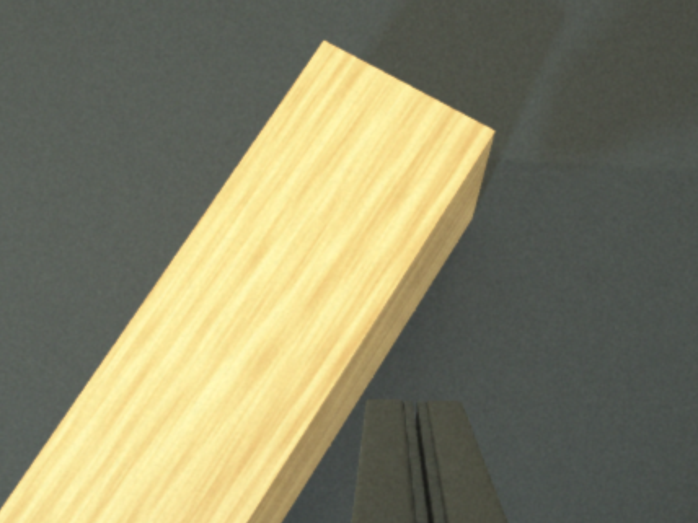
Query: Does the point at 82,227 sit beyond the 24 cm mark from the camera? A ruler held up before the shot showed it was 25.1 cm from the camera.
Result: yep
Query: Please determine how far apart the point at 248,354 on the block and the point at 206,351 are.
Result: roughly 1.1 cm
